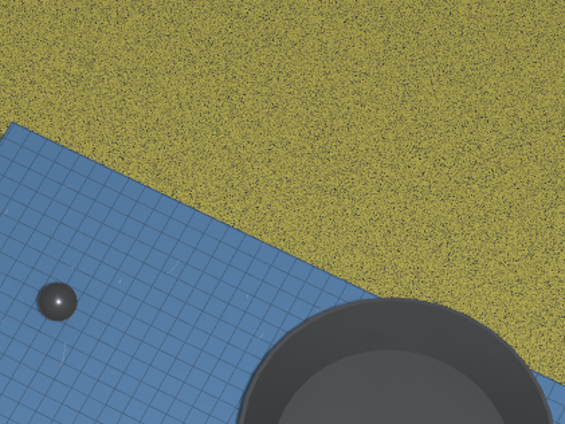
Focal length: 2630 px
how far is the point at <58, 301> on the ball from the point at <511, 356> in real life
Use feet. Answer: Roughly 1.2 feet
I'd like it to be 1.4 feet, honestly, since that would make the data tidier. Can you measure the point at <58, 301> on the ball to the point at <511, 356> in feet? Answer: Roughly 1.2 feet
